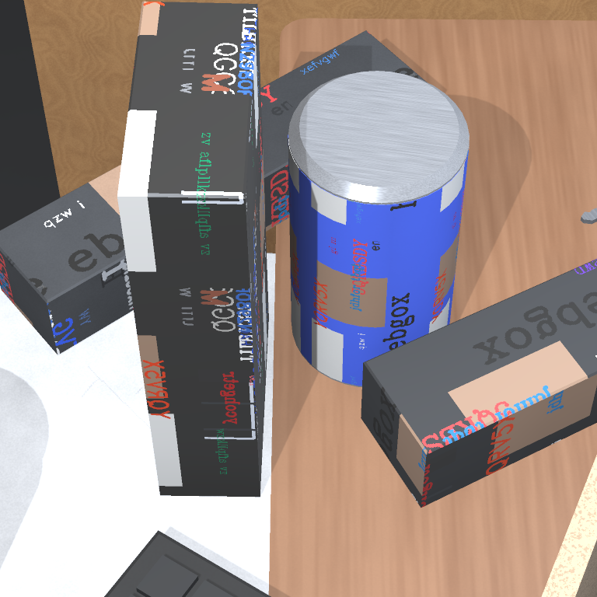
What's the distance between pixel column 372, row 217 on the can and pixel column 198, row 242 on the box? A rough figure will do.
Roughly 9 cm.
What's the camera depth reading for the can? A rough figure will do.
Roughly 58 cm.
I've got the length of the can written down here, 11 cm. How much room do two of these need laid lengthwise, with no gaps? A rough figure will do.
22 cm.
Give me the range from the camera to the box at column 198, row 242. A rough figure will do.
Roughly 50 cm.
